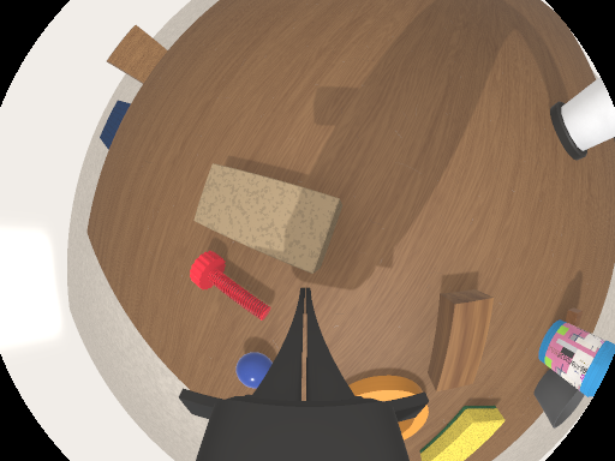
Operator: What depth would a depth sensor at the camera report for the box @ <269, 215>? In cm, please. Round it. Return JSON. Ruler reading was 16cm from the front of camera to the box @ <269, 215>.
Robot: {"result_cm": 16}
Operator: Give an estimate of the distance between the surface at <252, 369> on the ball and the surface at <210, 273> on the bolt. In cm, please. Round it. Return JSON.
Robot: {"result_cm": 10}
